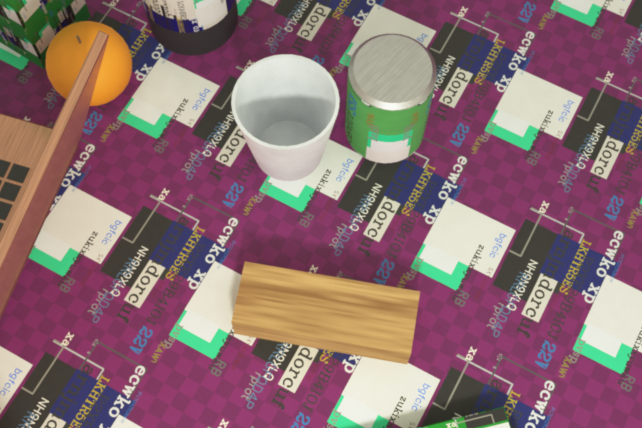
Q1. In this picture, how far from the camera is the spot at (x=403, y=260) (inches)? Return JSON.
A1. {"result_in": 33.2}

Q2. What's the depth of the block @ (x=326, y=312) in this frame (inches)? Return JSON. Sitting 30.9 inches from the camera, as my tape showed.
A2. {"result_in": 30.9}

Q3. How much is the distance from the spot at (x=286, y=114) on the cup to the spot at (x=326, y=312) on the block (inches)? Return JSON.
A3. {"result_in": 8}

